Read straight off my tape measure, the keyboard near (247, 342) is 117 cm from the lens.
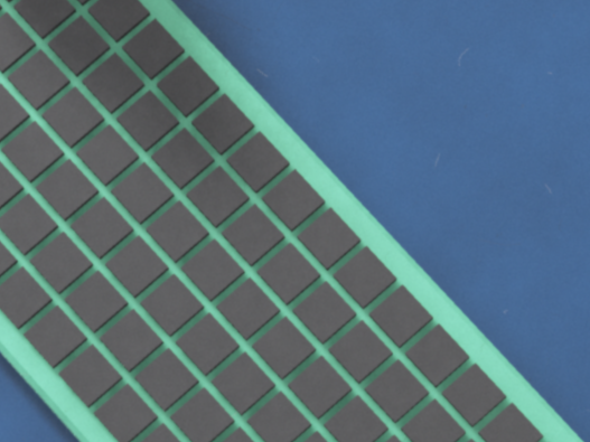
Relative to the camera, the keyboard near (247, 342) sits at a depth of 117 cm.
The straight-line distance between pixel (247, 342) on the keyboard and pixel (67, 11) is 13.9 cm.
